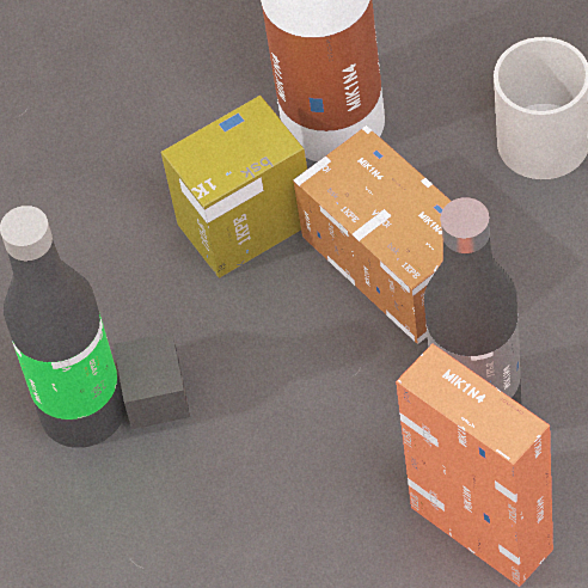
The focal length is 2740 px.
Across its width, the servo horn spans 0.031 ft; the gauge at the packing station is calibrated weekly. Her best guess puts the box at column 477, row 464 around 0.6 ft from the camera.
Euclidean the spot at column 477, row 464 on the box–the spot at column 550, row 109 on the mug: 1.3 ft
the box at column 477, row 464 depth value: 5.6 ft
